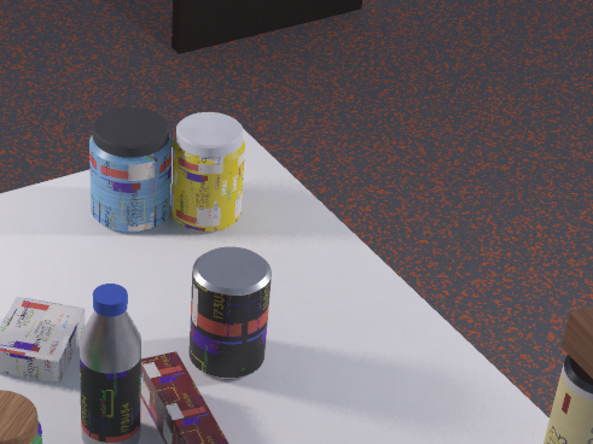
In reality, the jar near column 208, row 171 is 0.07 m wide.
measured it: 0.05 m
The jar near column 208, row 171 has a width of 0.05 m.
